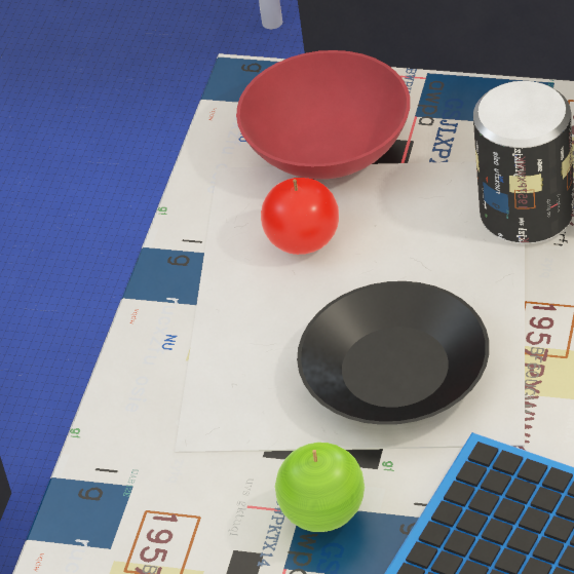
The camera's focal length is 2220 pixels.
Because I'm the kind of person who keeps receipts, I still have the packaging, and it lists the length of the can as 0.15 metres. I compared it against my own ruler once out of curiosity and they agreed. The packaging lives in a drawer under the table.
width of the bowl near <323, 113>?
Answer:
0.17 metres
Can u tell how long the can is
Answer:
0.15 metres end to end.
